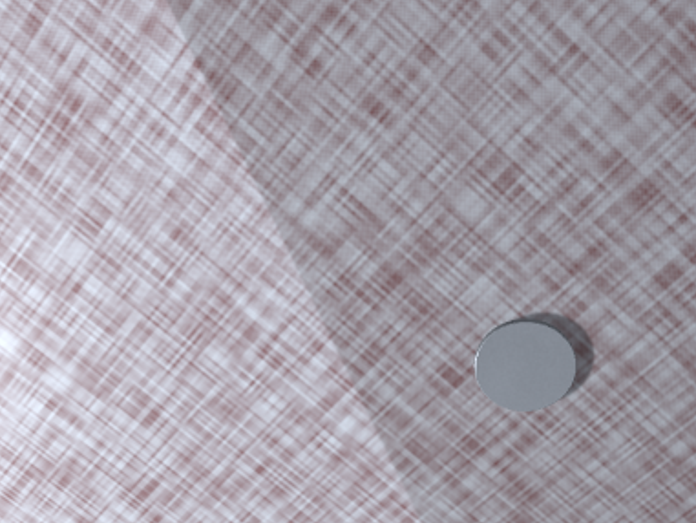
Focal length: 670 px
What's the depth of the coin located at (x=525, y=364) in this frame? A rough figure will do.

around 14 cm

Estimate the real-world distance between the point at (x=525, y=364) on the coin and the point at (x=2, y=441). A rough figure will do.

around 13 cm

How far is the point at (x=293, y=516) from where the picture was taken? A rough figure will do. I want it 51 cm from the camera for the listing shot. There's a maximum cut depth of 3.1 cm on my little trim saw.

around 17 cm

